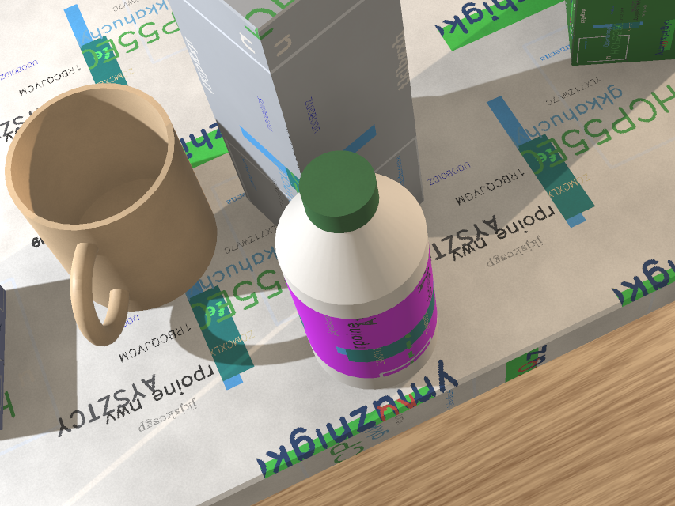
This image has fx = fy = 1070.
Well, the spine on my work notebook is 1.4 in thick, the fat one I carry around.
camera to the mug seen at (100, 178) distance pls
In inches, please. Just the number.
22.7
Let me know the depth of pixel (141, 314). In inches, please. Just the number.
21.8
